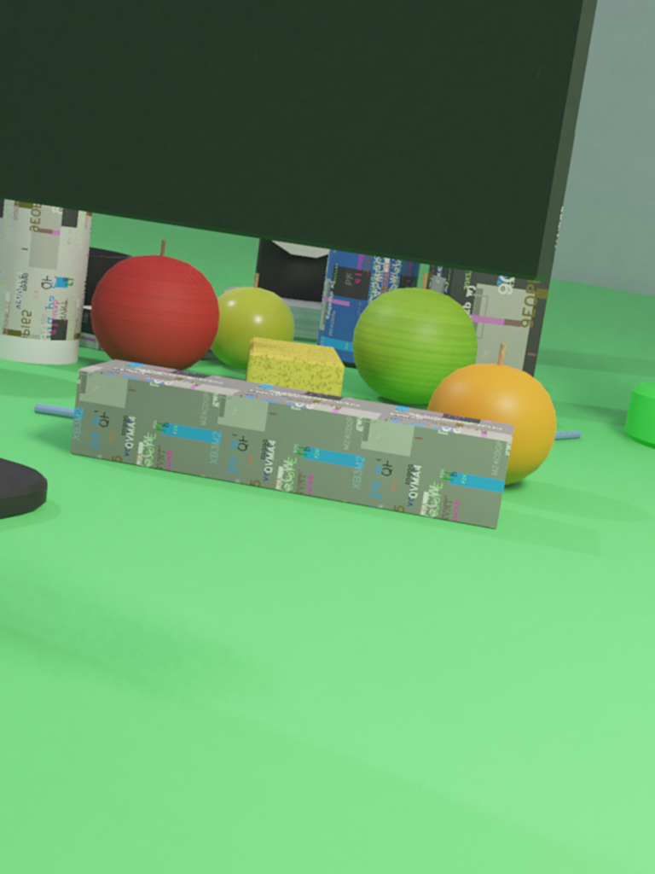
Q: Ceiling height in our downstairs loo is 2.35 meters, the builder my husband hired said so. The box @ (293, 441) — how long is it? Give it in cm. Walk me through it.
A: Distance ≈ 48.4 cm
Opposite edges: (75, 405), (505, 477)
Span in pixels = √((505 - 75)² + (477 - 405)²) = 436 px
Focal length ≈ 1190 px
Physical span = distance · span in pixels / focal length = 48.4 · 436 / 1190 = 17.7 cm
